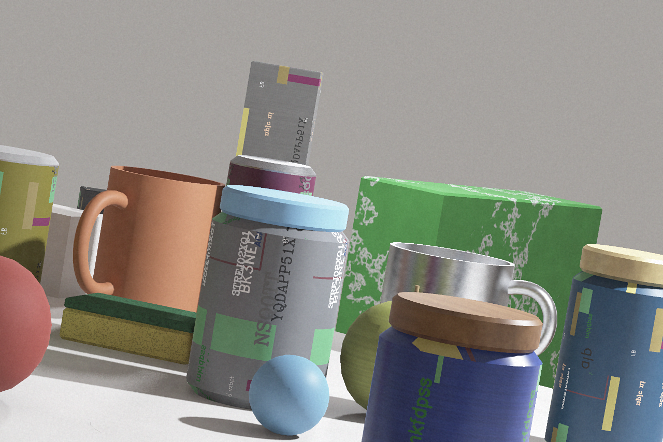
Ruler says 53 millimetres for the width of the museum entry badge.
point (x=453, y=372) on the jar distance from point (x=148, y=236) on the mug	512 millimetres
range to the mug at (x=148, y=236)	1454 millimetres
